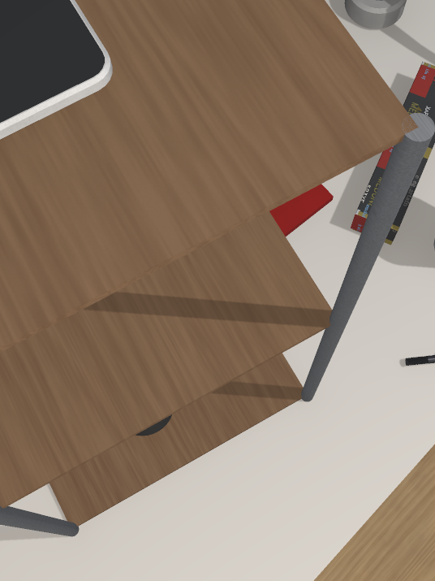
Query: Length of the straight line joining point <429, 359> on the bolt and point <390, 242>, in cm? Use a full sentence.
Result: Point <429, 359> on the bolt and point <390, 242> are 12.9 centimeters apart.
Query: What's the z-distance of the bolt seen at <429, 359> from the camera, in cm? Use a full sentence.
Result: The distance between the lens and the bolt seen at <429, 359> is 77.7 centimeters.
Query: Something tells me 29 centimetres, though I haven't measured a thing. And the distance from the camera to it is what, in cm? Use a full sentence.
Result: The z-distance from the camera to the bolt seen at <429, 359> is 77.7 centimeters.
